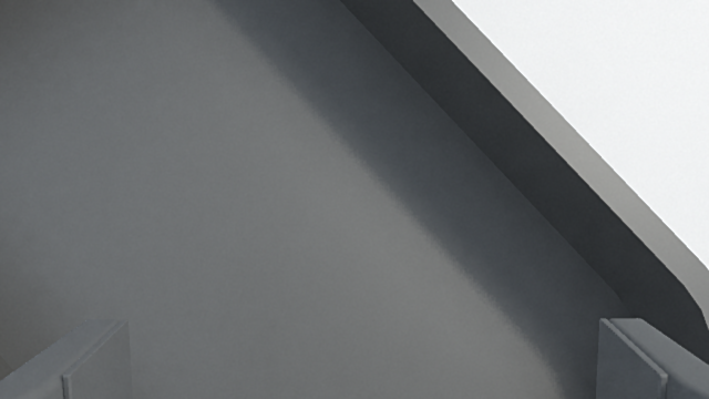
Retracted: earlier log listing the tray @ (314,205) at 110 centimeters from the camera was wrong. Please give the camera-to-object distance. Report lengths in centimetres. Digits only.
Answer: 18.9
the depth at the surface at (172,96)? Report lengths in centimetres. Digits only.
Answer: 19
